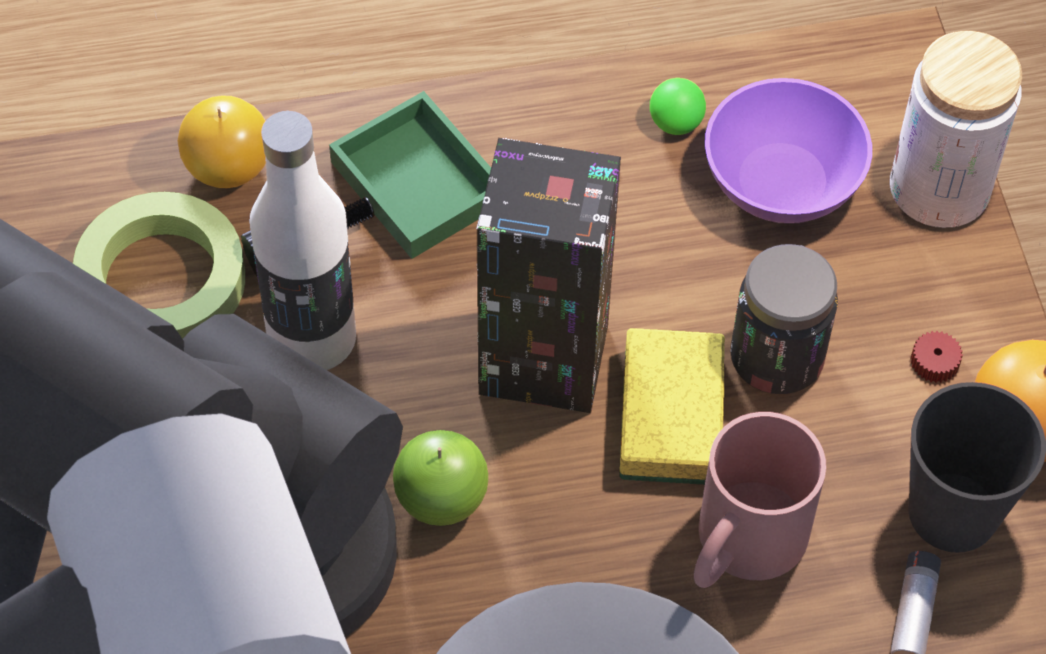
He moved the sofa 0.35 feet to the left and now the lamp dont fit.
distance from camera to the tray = 6 feet
